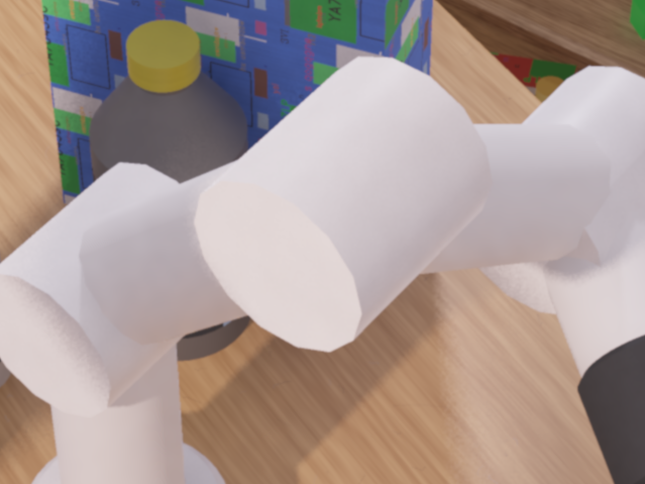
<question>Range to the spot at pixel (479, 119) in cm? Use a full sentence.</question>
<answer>Along the camera's viewing axis, the spot at pixel (479, 119) is 120cm out.</answer>
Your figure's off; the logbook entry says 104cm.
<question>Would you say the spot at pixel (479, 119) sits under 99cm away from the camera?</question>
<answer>no</answer>
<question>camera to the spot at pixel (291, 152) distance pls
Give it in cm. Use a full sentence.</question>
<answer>The spot at pixel (291, 152) is at a depth of 64cm.</answer>
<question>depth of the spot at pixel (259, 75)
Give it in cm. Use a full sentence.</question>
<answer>The distance between the lens and the spot at pixel (259, 75) is 91cm.</answer>
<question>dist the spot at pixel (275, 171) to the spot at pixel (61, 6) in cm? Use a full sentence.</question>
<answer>A straight line from the spot at pixel (275, 171) to the spot at pixel (61, 6) would be 31cm long.</answer>
